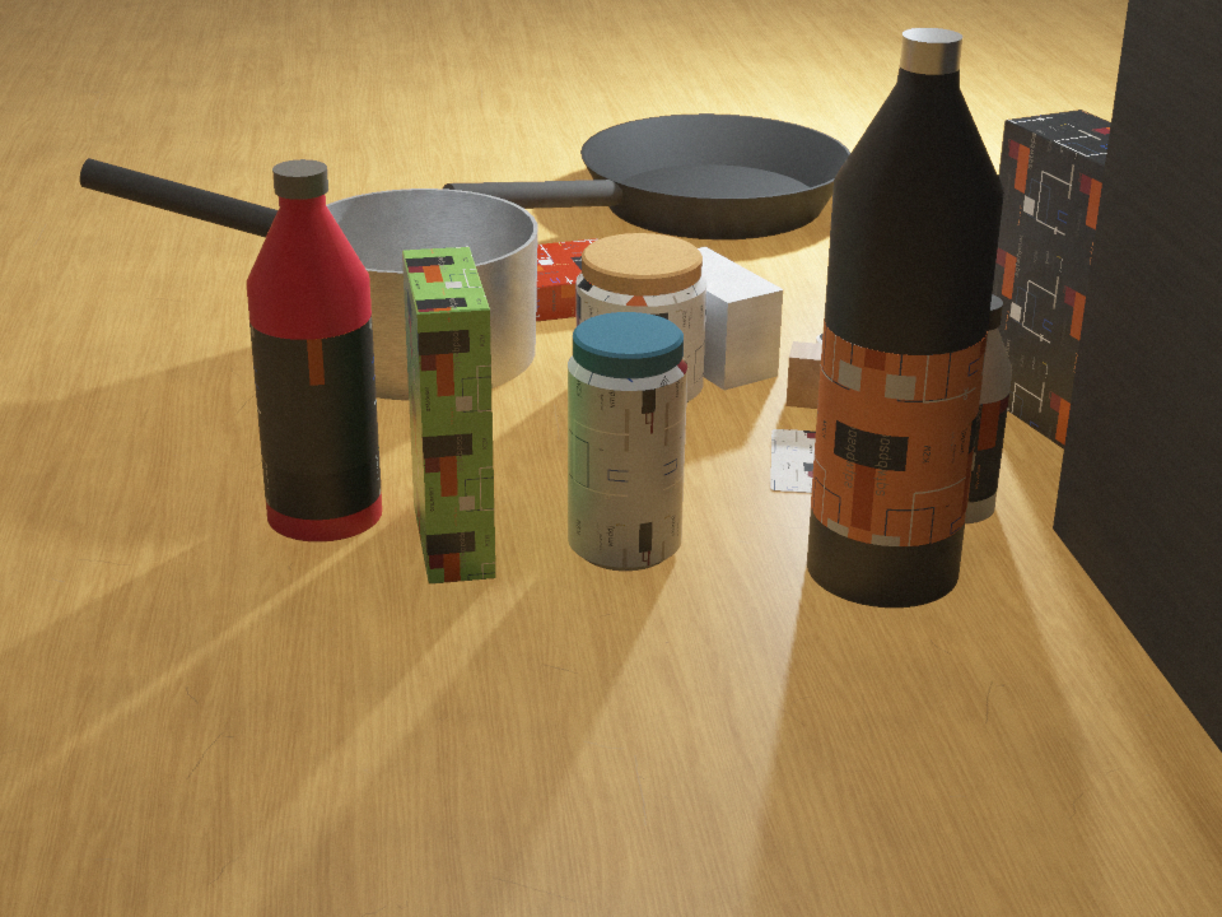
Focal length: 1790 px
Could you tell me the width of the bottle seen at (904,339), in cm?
8.6 centimetres
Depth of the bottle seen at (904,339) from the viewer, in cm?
92.9 centimetres
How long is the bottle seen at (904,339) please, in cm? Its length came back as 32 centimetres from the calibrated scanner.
32 centimetres
